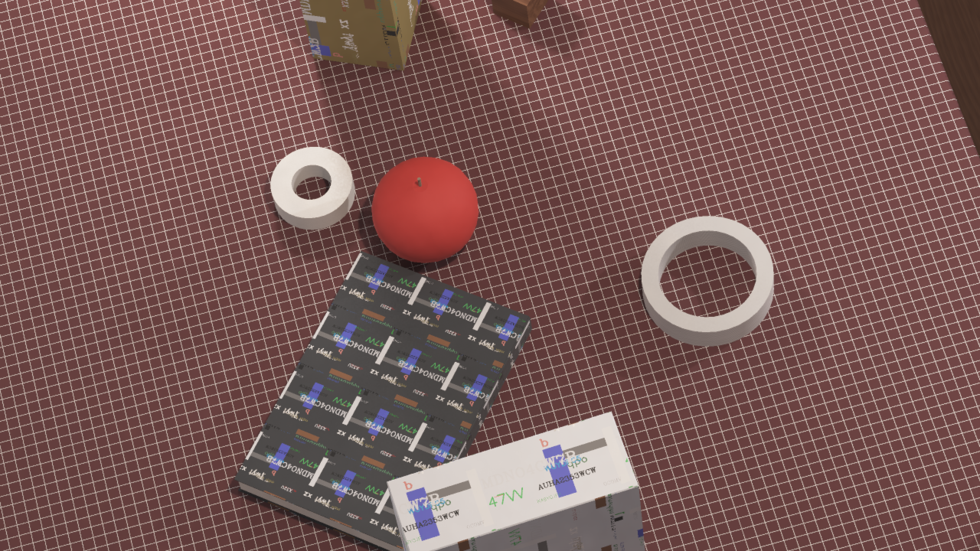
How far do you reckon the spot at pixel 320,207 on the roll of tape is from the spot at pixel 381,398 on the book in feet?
0.6 ft
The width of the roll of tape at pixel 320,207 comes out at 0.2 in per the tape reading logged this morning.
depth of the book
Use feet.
8.4 ft
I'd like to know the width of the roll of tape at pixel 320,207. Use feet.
I think there's been a mix-up: it looks like 0.2 ft, not 0.2 in.
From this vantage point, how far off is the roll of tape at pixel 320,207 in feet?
8.6 ft
